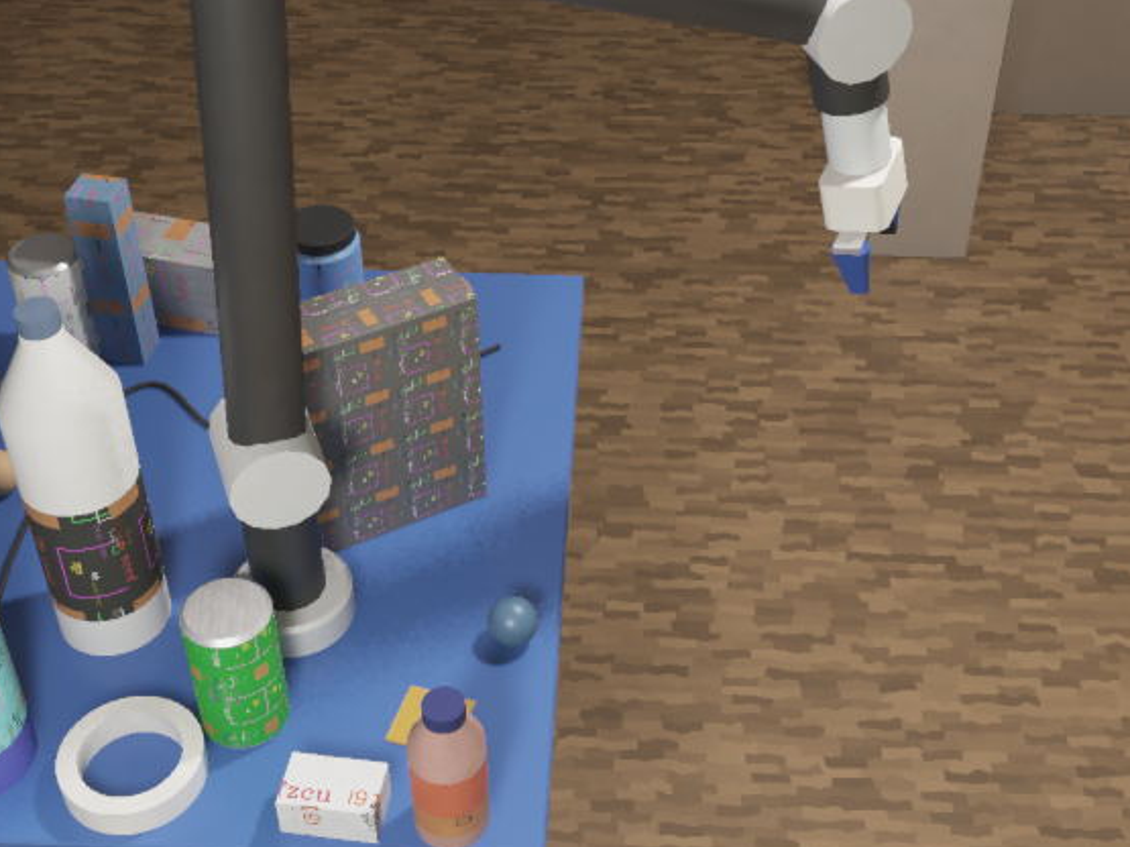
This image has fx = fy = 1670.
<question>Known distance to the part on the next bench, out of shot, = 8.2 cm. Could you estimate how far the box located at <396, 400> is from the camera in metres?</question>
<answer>About 1.329 meters</answer>
